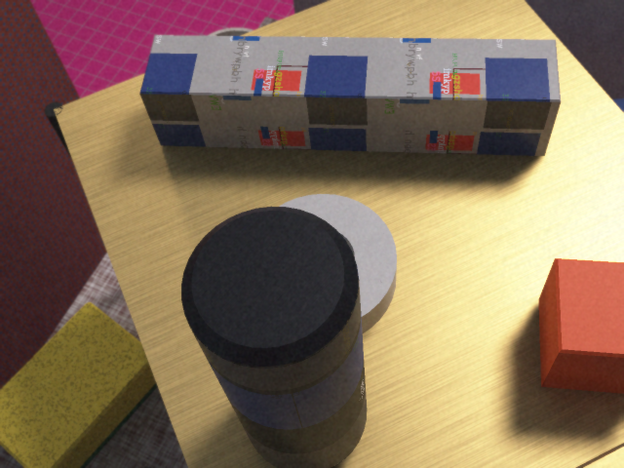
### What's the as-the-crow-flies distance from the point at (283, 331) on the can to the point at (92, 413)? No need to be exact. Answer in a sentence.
A straight line from the point at (283, 331) on the can to the point at (92, 413) would be 36 centimeters long.

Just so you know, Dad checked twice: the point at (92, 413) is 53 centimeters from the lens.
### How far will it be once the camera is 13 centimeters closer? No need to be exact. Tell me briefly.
It works out to 40 centimeters.

